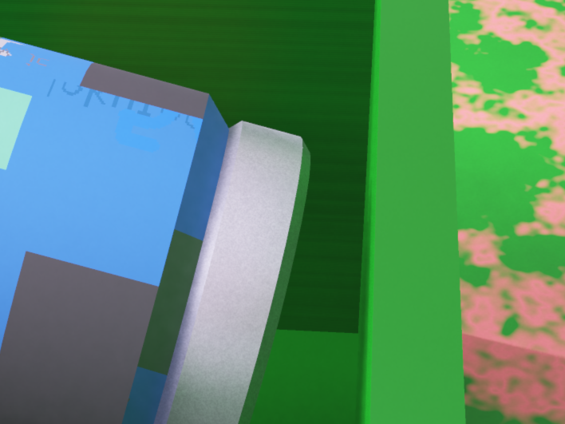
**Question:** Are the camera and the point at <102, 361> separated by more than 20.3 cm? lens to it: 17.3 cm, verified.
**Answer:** no

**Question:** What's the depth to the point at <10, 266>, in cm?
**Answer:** 17.2 cm

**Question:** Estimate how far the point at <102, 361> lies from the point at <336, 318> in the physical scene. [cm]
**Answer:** 14.5 cm

